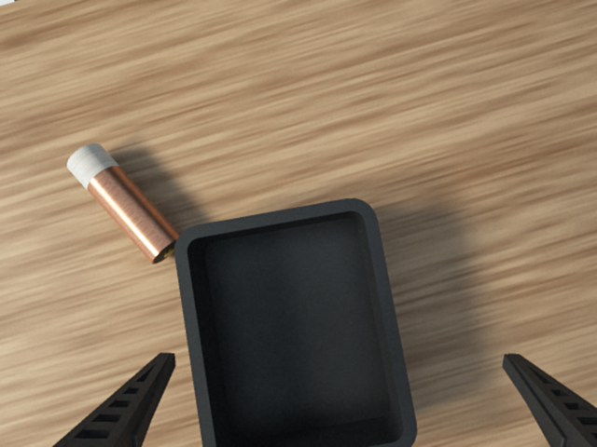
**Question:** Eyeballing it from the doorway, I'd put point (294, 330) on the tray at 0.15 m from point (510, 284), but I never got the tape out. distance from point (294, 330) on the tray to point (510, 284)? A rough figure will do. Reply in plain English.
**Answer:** Looks like 0.12 m.

